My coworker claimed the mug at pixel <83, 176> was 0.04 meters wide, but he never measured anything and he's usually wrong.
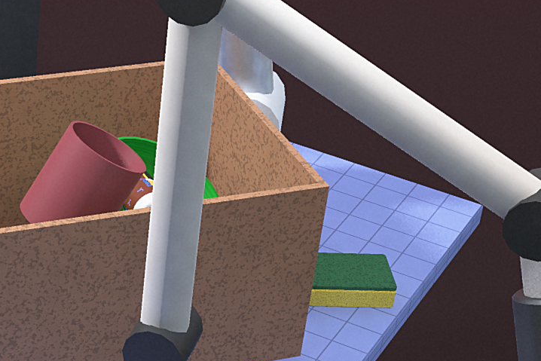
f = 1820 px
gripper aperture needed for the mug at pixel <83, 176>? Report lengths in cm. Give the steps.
Depth ≈ 186.2 cm
Edge pixels: (46, 163), (119, 209)
Span in the image = √((119 - 46)² + (209 - 163)²) = 86 px
Actual span = depth · span in the image / focal length = 186.2 · 86 / 1820 = 8.8 cm
